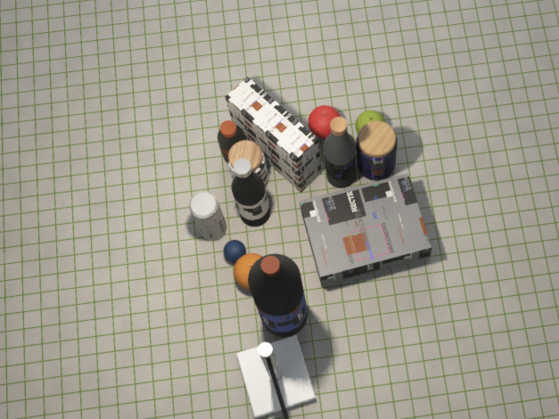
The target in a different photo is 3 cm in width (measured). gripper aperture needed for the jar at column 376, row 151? 7 cm
